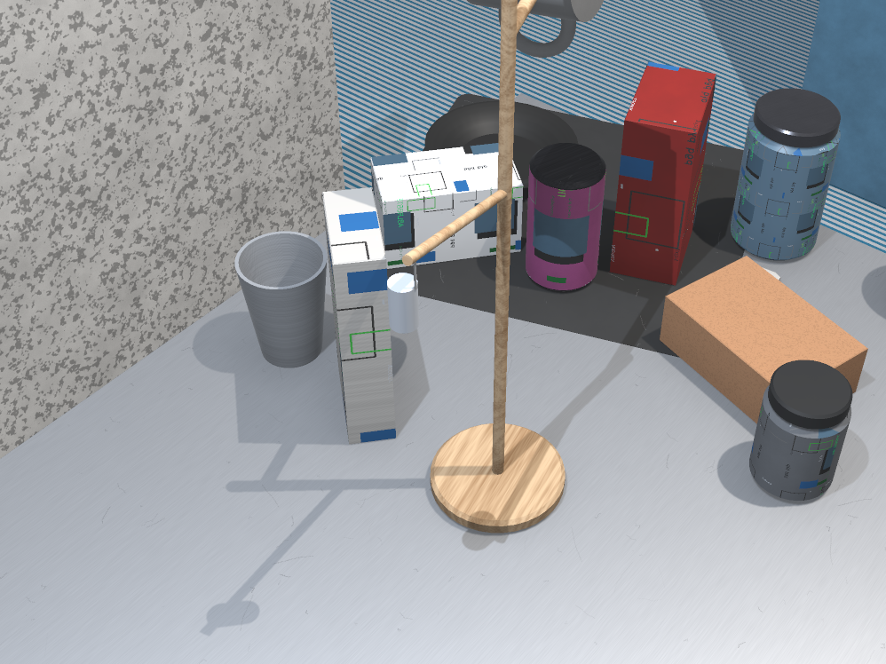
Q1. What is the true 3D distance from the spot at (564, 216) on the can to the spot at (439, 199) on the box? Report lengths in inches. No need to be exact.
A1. 5

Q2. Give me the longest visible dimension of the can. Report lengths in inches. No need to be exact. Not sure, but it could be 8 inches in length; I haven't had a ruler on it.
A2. 5

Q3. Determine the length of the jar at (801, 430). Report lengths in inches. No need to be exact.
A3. 4

